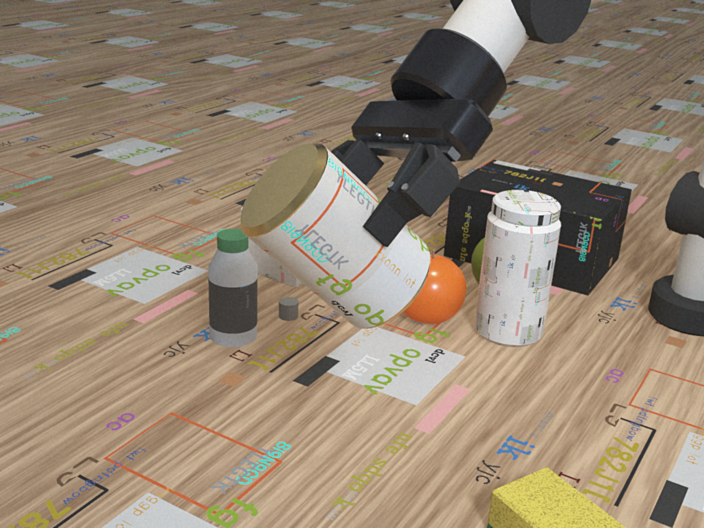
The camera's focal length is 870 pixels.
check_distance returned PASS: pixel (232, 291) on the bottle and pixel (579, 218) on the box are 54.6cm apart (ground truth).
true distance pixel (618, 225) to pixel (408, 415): 58.4cm
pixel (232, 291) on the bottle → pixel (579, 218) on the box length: 54.6cm
